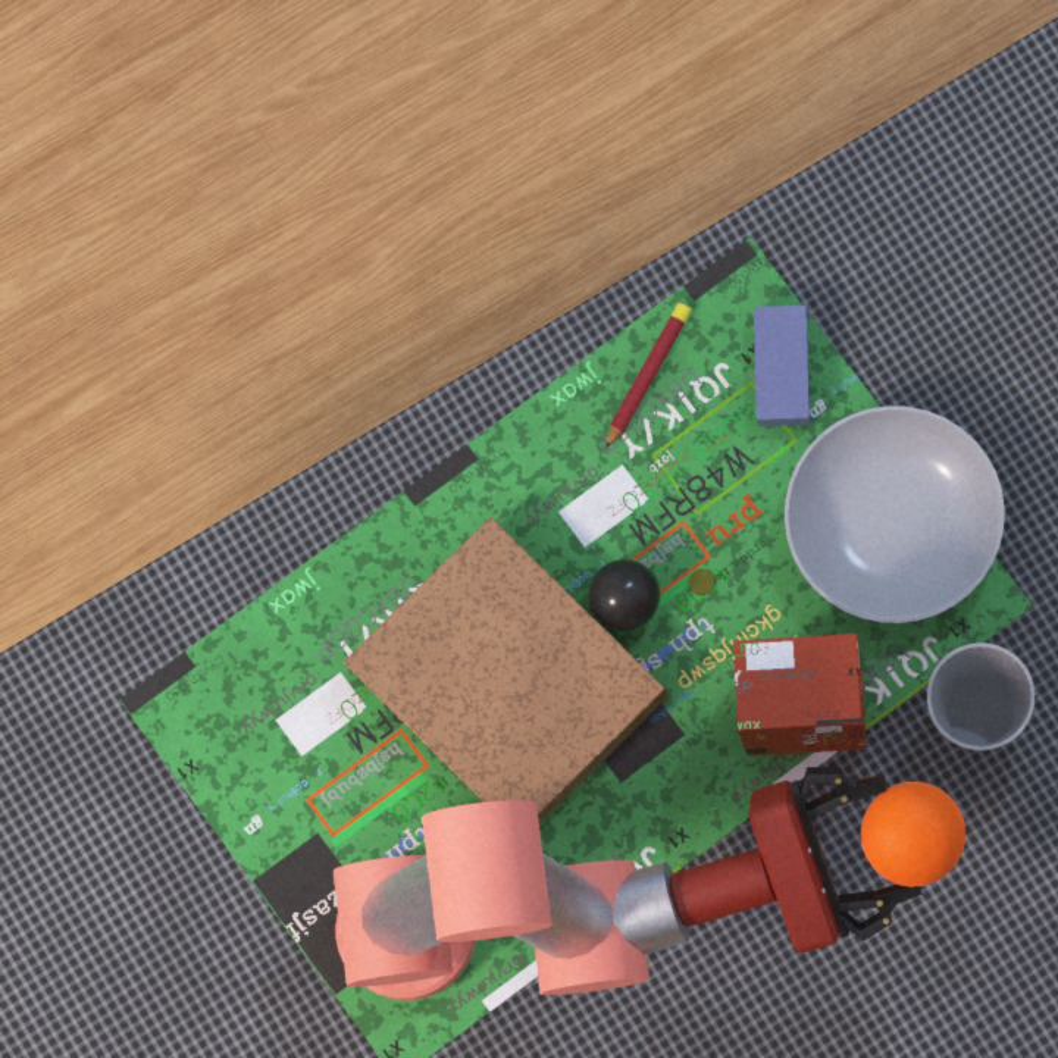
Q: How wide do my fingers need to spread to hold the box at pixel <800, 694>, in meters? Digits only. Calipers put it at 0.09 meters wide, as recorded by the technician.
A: 0.09
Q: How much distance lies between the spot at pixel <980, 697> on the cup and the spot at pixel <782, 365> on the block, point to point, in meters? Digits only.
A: 0.29
